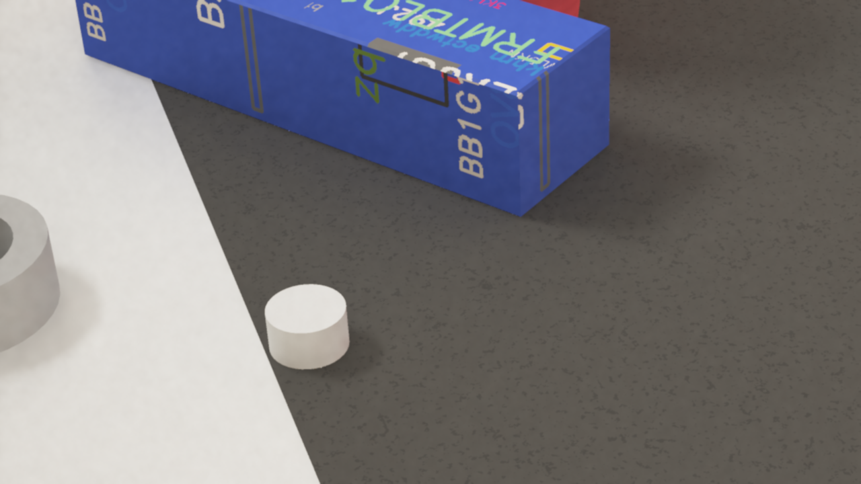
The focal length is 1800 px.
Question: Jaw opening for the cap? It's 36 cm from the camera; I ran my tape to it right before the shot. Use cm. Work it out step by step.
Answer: Depth = 36.0 cm (your figure)
Endpoints: (267, 330), (347, 323)
Span in the image = sqrt((347 - 267)^2 + (330 - 323)^2) = 80 px
Actual span = depth * span in the image / focal length = 36.0 * 80 / 1800 = 1.6 cm
